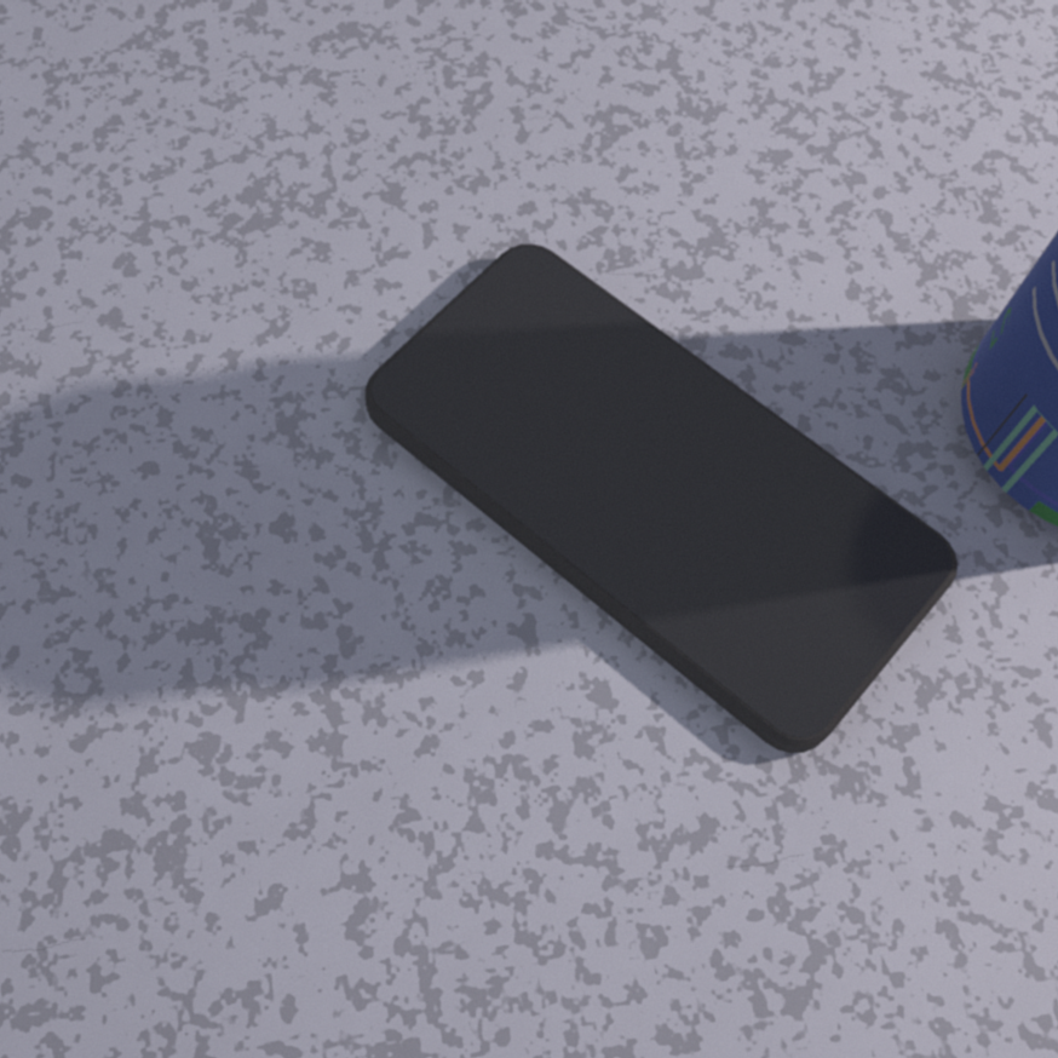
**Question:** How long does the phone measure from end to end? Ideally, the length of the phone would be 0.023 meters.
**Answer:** 0.145 meters.

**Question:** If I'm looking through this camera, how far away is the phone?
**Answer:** 0.332 meters.

